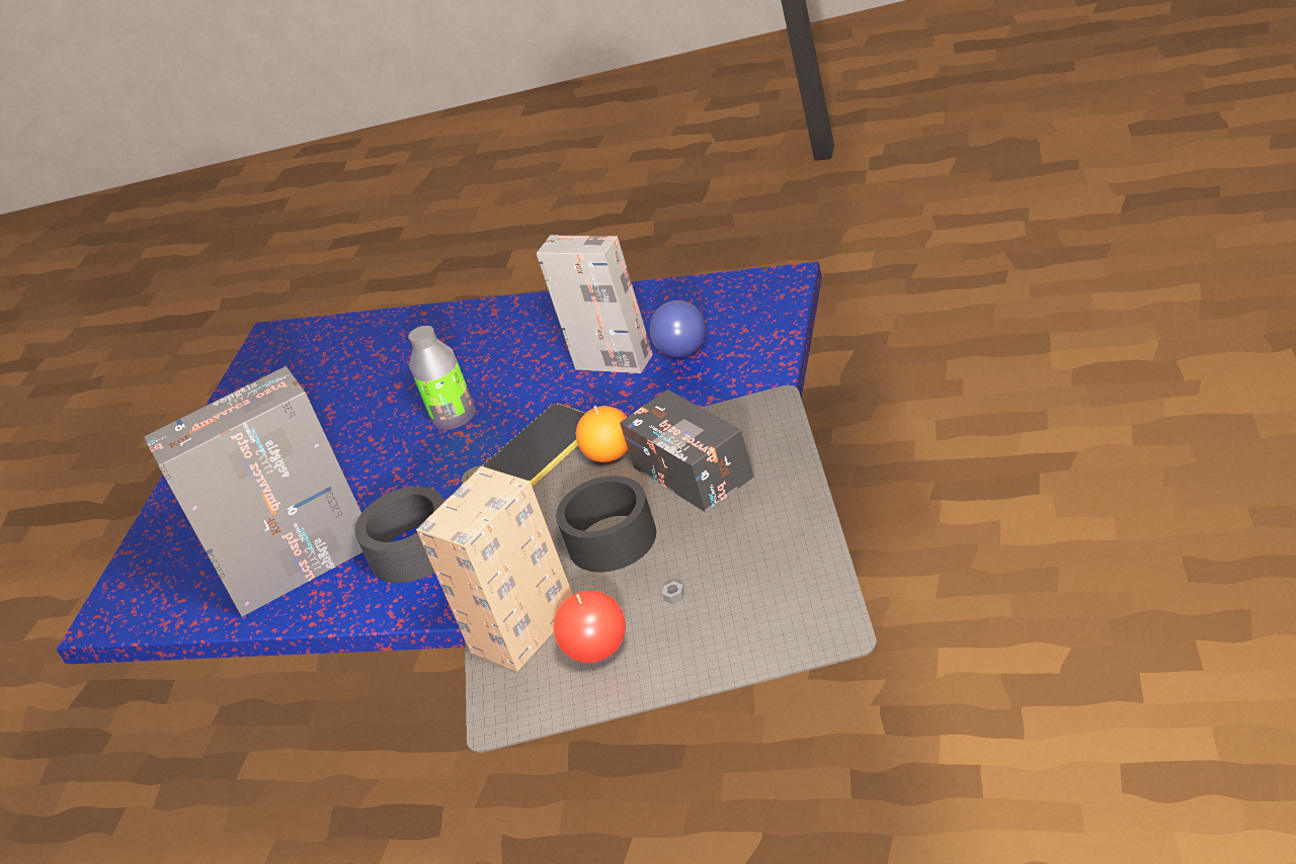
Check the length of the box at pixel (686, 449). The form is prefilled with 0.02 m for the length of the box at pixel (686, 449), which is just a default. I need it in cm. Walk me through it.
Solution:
Distance from the camera ≈ 172.7 cm
Endpoints: (632, 414), (743, 484)
Apparent size = √((743 − 632)² + (484 − 414)²) = 131 px
Focal length ≈ 1640 px
Real size = distance from the camera × apparent size ÷ focal length = 172.7 × 131 ÷ 1640 = 13.8 cm
